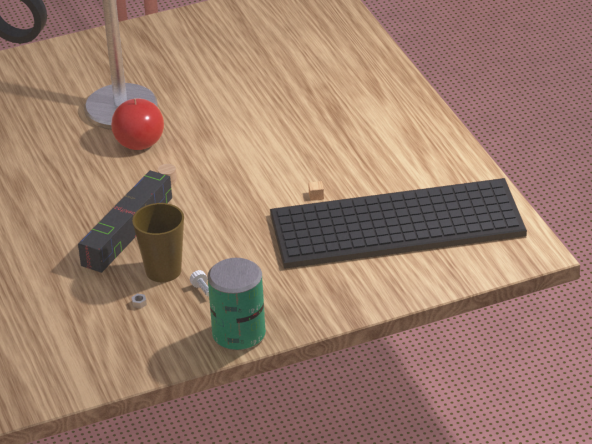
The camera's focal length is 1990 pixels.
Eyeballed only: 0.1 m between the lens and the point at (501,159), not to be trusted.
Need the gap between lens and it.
Around 4.19 m.
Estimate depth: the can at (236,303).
About 2.66 m from the camera.
